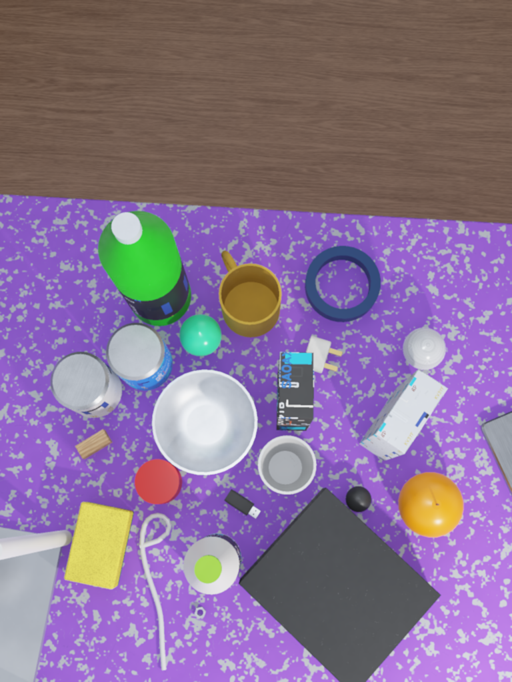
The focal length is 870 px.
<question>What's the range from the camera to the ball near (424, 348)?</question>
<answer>Somewhere near 1.15 m.</answer>
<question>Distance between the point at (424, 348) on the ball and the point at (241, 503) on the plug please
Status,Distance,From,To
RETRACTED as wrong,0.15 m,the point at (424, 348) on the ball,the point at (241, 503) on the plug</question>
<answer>Roughly 0.32 m in a straight line.</answer>
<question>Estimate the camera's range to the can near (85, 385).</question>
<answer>It's roughly 1.08 m from the lens.</answer>
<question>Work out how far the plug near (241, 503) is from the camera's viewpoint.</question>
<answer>Maybe 1.16 m.</answer>
